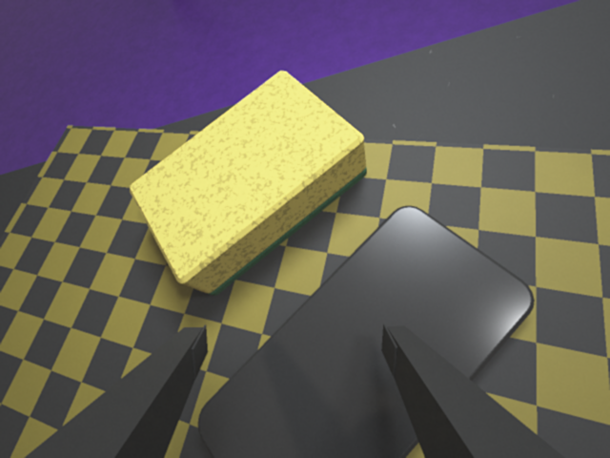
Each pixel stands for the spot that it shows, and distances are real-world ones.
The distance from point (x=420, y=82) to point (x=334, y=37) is 1588 mm.
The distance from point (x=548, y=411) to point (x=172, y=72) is 2049 mm.
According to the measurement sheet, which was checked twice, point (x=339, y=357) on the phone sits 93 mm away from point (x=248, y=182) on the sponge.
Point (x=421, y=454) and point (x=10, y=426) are 216 mm apart.
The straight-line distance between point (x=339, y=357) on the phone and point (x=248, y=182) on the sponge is 93 mm.
